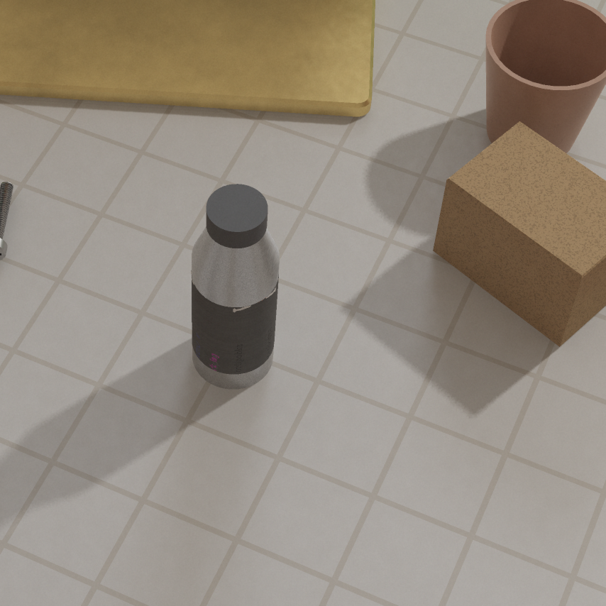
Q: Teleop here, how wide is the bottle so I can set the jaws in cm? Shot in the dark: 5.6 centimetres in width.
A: about 4.3 centimetres
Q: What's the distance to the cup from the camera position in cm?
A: about 96.1 centimetres
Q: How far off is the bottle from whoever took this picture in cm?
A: about 79.7 centimetres
